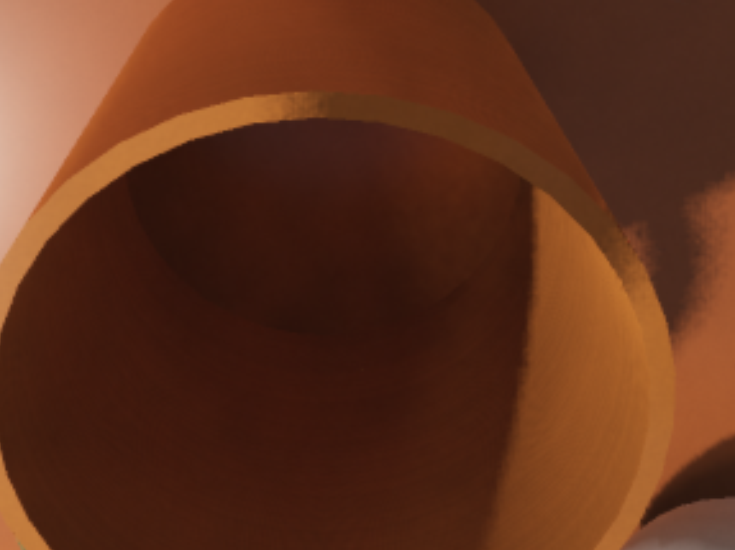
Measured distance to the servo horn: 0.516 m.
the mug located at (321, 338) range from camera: 0.23 m
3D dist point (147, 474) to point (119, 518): 0.013 m
